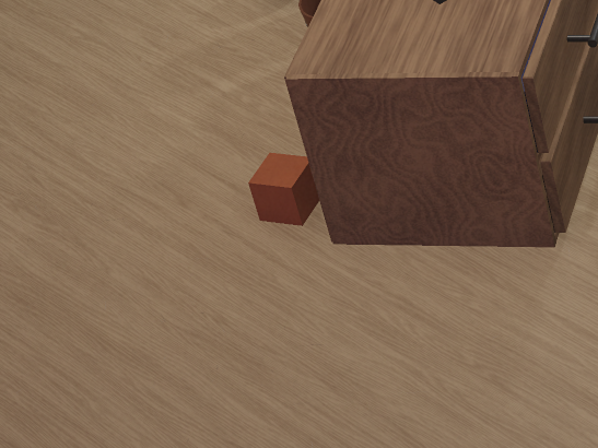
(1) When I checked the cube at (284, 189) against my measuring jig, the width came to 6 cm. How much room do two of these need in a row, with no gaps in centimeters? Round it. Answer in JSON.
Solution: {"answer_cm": 12}
